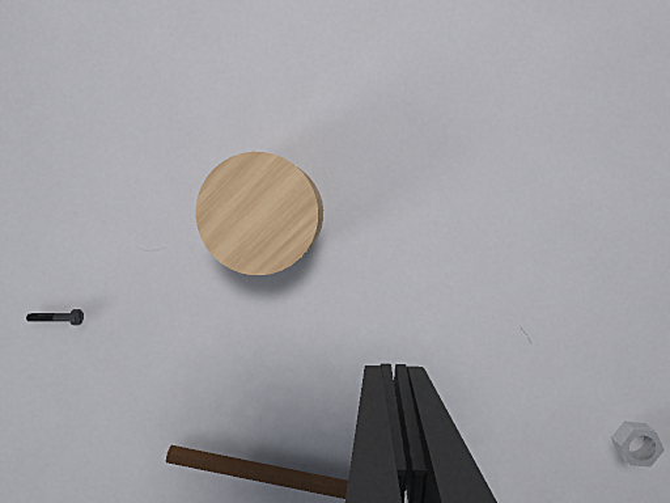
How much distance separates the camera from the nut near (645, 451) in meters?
~0.175 meters
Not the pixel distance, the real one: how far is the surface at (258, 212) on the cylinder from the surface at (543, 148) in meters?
~0.099 meters
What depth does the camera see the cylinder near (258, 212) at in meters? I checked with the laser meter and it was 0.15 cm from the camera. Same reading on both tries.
About 0.15 meters, going by the photo. Is 0.15 cm a typo?
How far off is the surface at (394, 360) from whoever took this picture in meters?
~0.179 meters
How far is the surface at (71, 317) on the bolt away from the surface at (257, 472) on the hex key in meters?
~0.086 meters
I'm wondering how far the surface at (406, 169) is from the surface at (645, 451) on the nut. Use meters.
~0.13 meters
